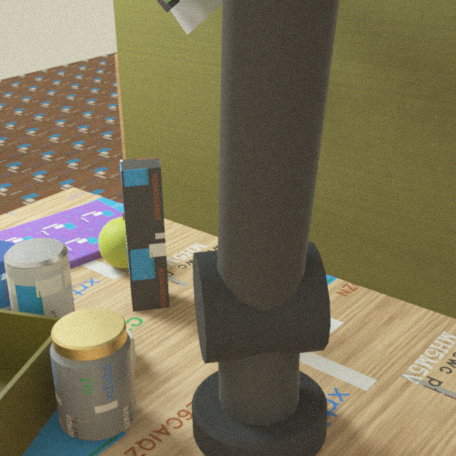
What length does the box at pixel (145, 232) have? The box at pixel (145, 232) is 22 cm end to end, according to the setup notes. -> The longest visible dimension of the box at pixel (145, 232) is 22 cm.
